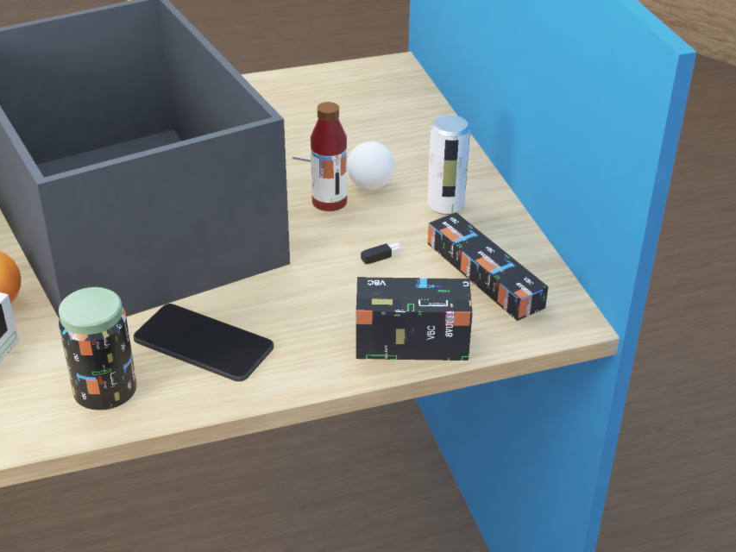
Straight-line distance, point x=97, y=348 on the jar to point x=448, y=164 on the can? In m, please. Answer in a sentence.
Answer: The 3D distance between point x=97, y=348 on the jar and point x=448, y=164 on the can comes to 0.56 meters.
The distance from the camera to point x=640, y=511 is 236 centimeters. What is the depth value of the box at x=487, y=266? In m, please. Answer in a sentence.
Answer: The z-distance from the camera to the box at x=487, y=266 is 1.6 meters.
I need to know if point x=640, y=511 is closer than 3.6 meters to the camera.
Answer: yep
